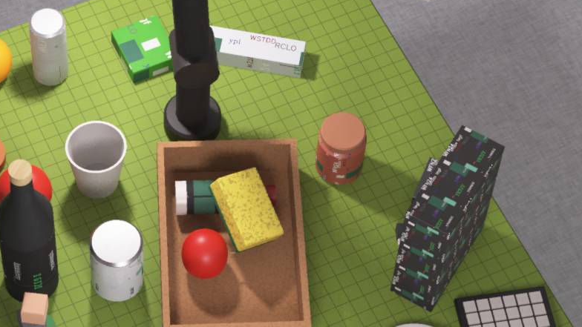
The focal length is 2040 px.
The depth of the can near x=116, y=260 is 2.77 m.
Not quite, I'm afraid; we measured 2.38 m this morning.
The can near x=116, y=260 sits 2.38 m from the camera.
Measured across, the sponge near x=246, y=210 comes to 0.06 m.
